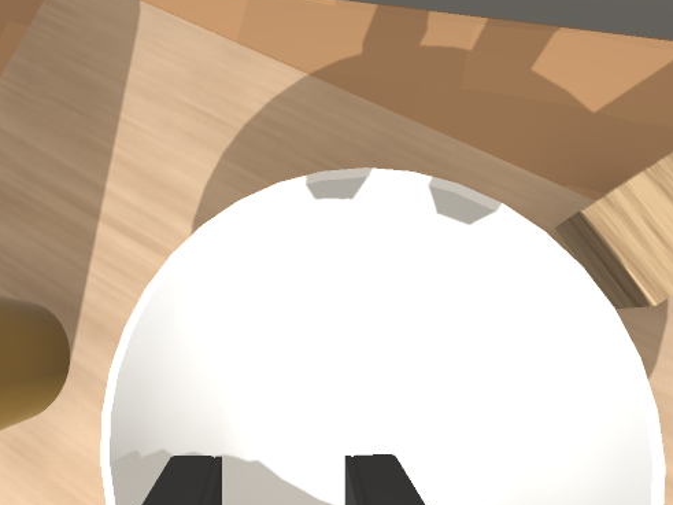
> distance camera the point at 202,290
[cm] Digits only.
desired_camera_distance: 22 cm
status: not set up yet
20
